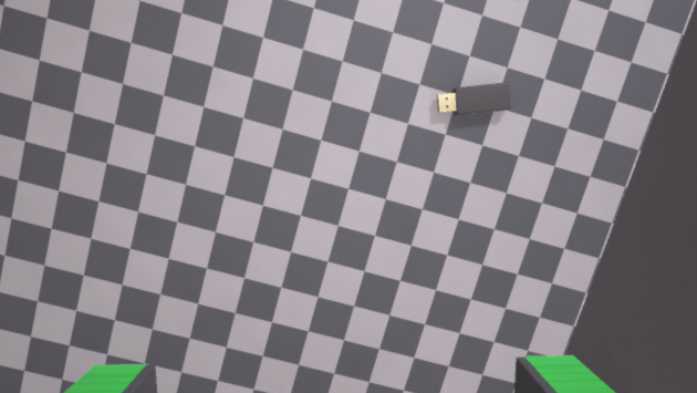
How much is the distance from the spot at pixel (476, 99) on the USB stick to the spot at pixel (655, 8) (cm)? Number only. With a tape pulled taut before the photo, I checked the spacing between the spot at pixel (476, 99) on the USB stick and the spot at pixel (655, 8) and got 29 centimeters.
29
